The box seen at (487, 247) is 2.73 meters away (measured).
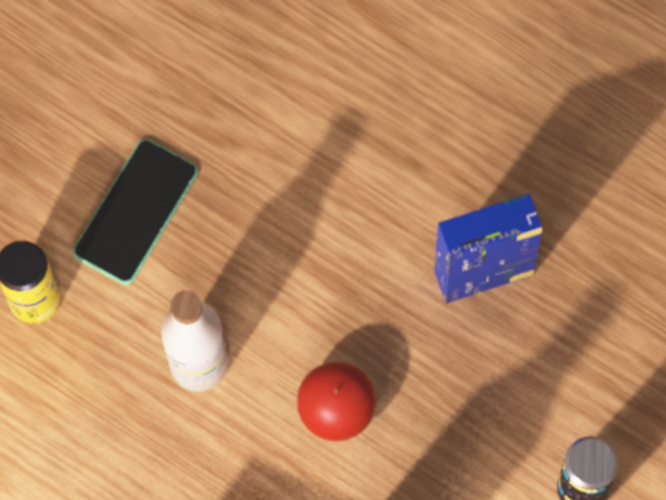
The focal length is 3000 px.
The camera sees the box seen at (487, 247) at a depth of 2.73 meters.
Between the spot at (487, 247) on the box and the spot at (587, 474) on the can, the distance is 0.22 meters.
